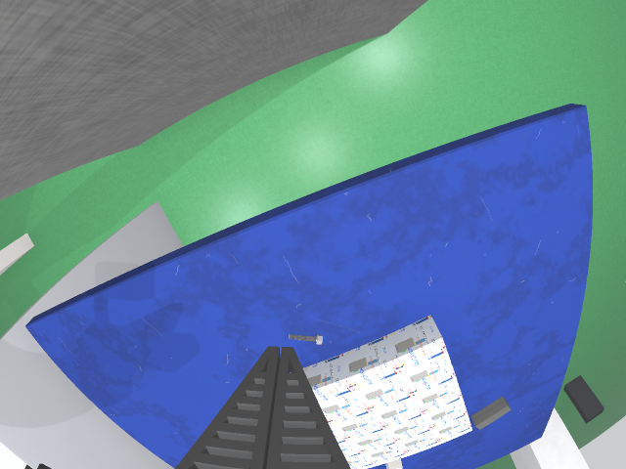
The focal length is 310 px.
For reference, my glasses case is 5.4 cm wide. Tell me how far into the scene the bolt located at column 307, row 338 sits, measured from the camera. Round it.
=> 31 cm
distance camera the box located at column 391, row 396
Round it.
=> 31 cm
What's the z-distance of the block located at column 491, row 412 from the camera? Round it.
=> 39 cm
